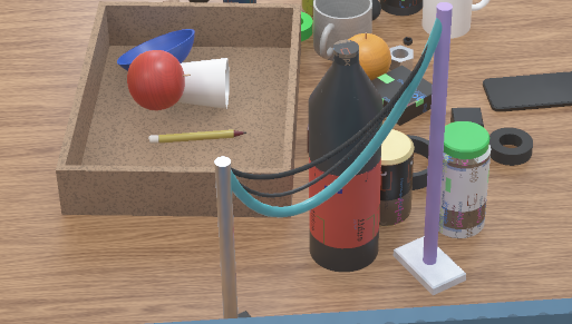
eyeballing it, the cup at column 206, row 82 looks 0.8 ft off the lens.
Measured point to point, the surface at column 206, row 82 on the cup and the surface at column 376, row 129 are 1.3 ft apart.
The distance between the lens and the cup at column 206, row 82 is 6.9 ft.
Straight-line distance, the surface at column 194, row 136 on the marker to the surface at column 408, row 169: 1.1 ft.
